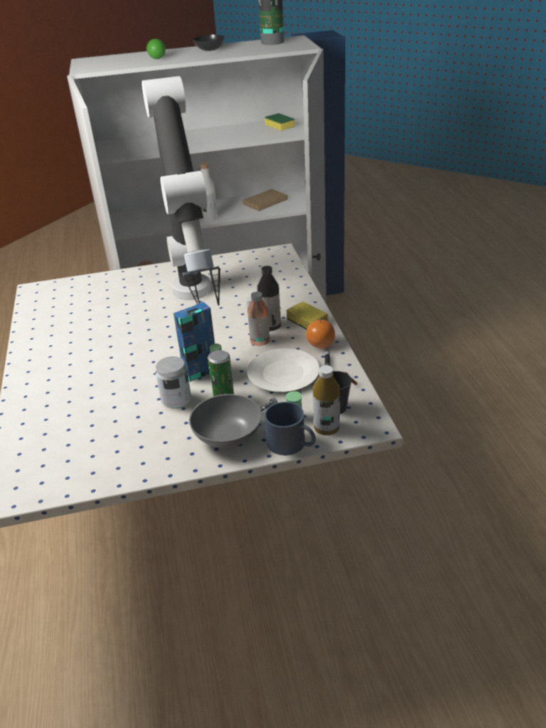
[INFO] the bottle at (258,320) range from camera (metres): 1.87
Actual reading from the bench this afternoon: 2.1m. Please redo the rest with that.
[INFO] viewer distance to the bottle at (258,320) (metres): 2.1
